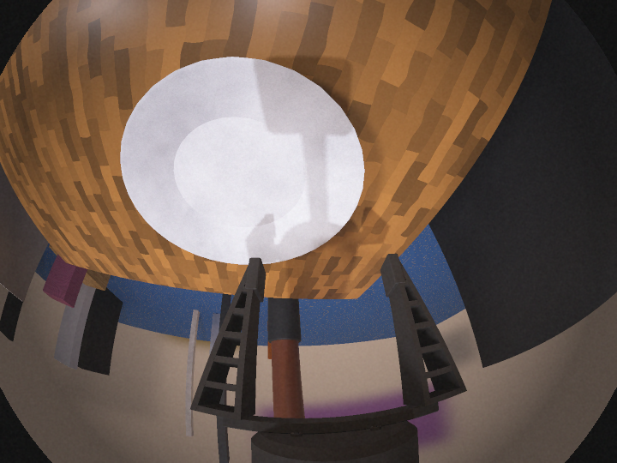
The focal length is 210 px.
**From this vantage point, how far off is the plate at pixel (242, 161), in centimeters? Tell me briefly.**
About 13.7 cm from the camera.

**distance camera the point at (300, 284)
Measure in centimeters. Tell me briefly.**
About 29.3 cm.

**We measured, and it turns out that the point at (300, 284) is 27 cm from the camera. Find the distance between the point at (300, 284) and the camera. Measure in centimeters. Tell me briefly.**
Based on your figure, 27 cm.

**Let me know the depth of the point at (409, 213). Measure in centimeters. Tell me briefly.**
The camera is 18.2 cm from the point at (409, 213).

